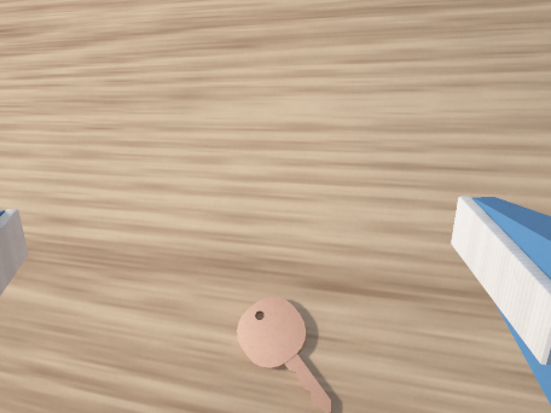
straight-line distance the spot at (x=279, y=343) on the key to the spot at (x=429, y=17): 8 inches
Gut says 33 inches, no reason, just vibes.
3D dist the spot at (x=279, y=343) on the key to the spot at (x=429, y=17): 8 inches
